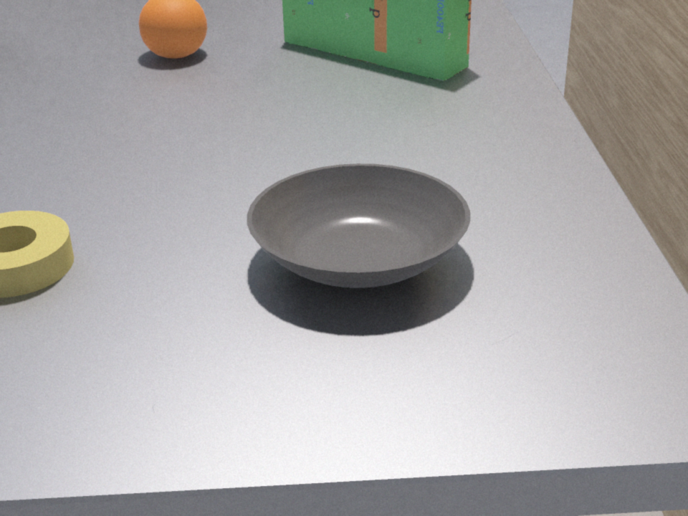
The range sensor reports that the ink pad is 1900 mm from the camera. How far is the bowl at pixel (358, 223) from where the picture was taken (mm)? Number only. 642
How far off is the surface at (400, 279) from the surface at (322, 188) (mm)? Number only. 111
